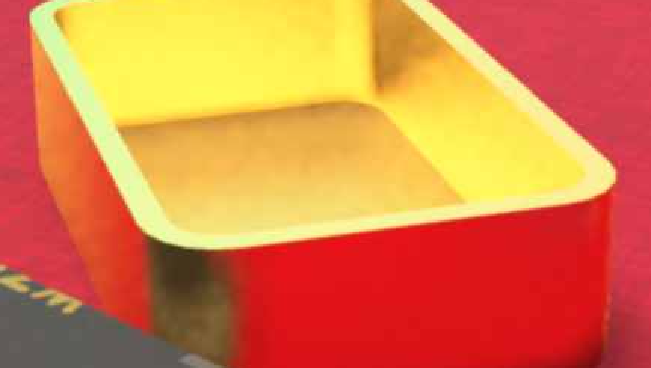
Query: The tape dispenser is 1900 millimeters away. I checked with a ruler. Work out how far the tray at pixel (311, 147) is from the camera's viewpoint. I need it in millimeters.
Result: 399
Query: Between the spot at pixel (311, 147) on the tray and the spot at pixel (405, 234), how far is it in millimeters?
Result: 100
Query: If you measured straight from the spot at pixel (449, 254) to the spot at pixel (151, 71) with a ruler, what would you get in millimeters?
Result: 120
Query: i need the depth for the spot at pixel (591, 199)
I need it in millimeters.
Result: 309
